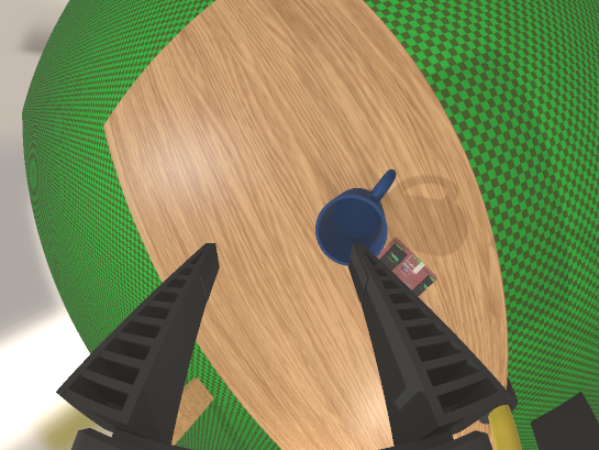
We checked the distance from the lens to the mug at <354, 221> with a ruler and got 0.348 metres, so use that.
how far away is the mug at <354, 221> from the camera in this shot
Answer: 0.348 metres from the camera.
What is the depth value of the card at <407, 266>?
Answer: Depth: 0.341 metres.
